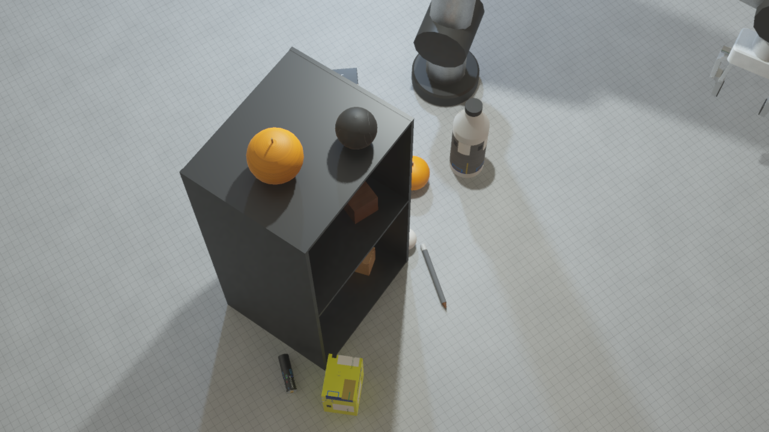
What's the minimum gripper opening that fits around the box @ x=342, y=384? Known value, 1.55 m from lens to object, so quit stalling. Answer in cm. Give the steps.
Distance ≈ 155.0 cm, as given
Edge pixels: (324, 381), (361, 387)
Size in the image = √((361 − 324)² + (387 − 381)²) = 37 px
Focal length ≈ 1060 px
Physical size = distance × size in the image / focal length = 155.0 × 37 / 1060 = 5.4 cm
